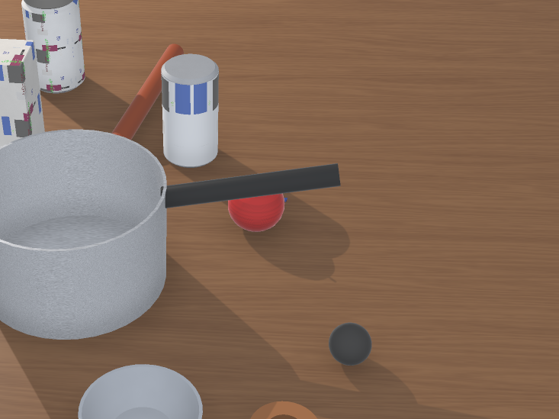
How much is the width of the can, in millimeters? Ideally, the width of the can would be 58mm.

64 mm.

